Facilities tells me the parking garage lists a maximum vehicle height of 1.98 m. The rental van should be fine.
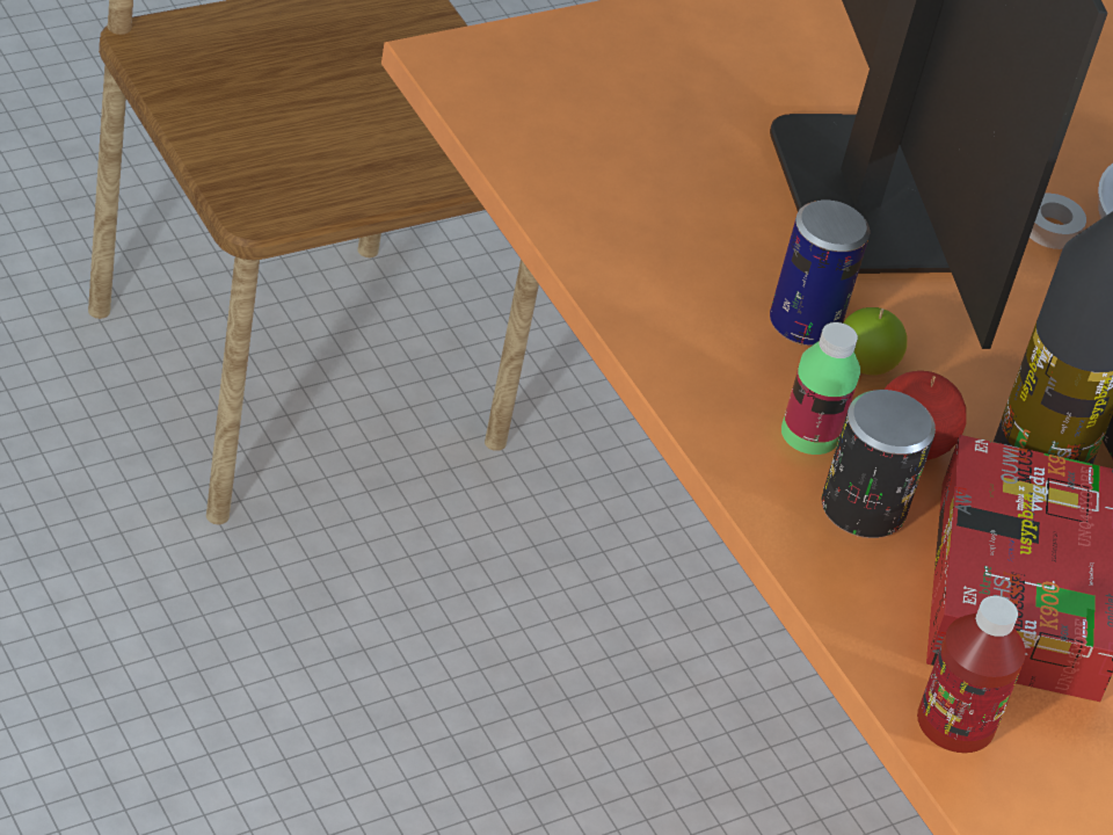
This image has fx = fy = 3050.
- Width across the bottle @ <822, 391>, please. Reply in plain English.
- Approximately 0.05 m.
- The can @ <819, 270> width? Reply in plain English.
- I'd estimate 0.06 m.
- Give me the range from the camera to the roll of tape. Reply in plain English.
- Approximately 2.91 m.
